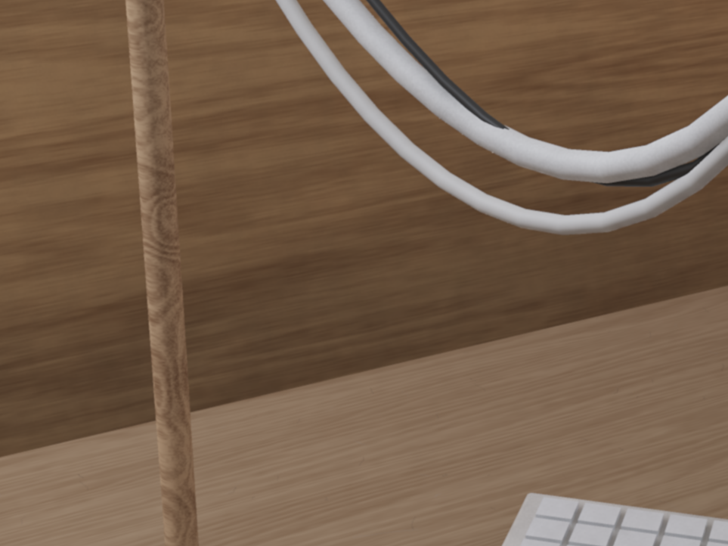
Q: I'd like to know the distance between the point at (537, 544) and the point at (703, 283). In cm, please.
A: Around 48.3 centimetres
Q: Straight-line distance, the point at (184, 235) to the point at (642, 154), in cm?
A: Around 56.1 centimetres
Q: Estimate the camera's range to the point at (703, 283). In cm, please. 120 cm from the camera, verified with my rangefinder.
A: 120 centimetres
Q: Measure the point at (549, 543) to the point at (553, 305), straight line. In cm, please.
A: Around 40.4 centimetres
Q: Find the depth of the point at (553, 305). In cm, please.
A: Around 114.6 centimetres
